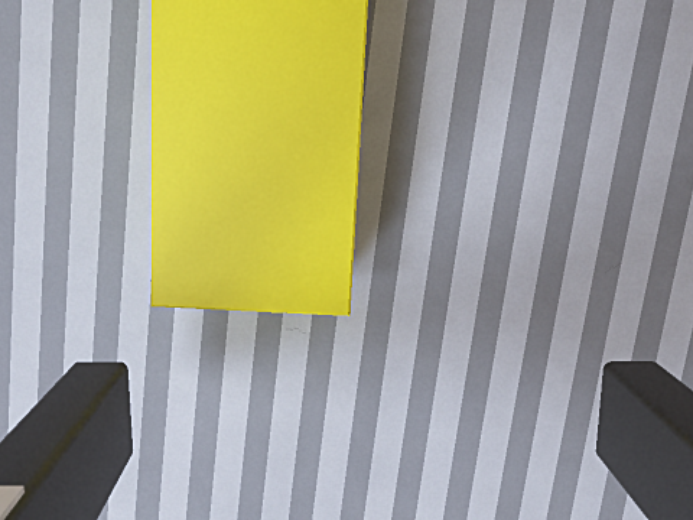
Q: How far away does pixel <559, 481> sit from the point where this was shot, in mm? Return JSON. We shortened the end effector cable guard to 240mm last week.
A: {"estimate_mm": 222}
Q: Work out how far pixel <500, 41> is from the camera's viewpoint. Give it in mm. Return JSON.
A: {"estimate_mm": 196}
